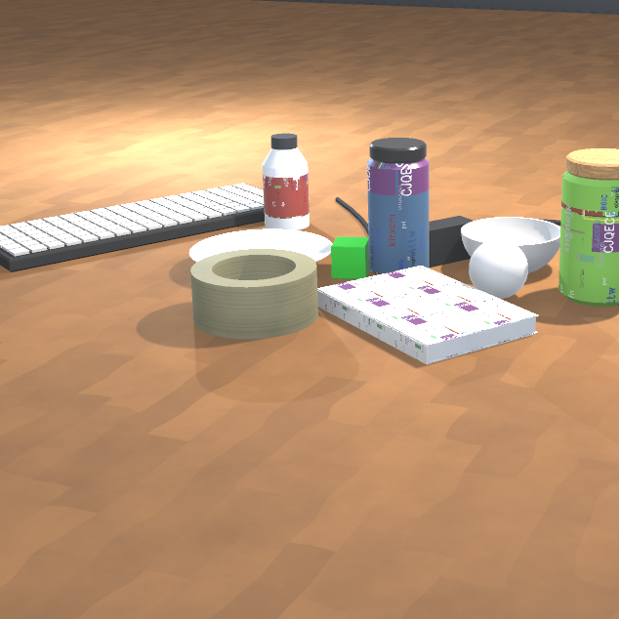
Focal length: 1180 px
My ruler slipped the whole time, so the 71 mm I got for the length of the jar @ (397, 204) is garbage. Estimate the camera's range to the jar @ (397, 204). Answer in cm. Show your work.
Physical span ~ 13.0 cm
Edge pixels: (397, 138), (398, 269)
Span in pixels = sqrt((398 - 397)**2 + (269 - 138)**2) = 131 px
Distance = focal length * physical span / span in pixels = 1180 * 13.0 / 131 = 117.1 cm
